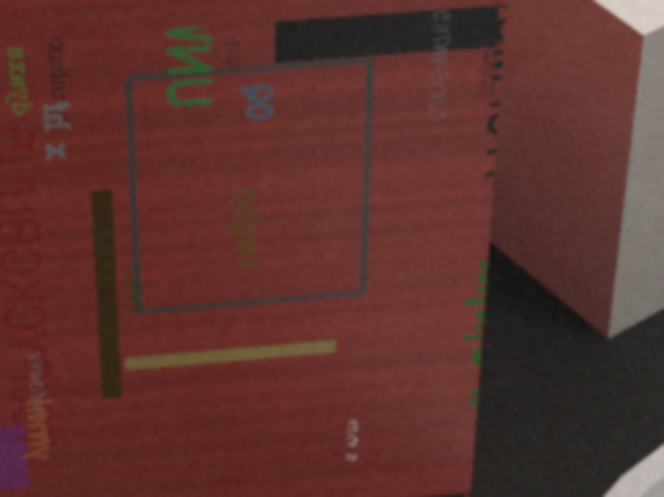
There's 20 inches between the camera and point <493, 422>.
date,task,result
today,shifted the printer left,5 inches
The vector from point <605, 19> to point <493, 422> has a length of 3 inches.
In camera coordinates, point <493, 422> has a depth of 20 inches.
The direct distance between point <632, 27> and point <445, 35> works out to 8 inches.
